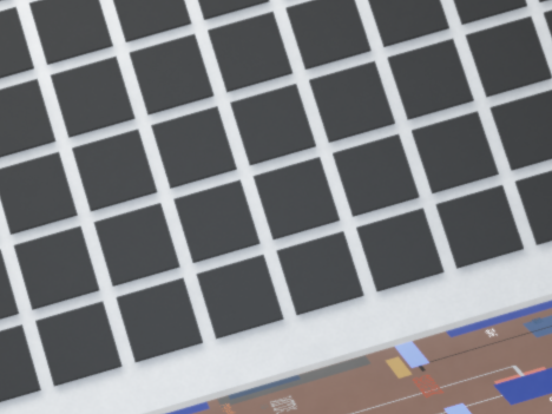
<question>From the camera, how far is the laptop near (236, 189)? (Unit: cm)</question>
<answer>Around 86.6 centimetres.</answer>
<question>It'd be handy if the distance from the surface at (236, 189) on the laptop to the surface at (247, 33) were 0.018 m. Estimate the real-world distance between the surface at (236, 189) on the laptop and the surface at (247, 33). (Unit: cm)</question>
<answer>Straight line: 3.9 centimetres.</answer>
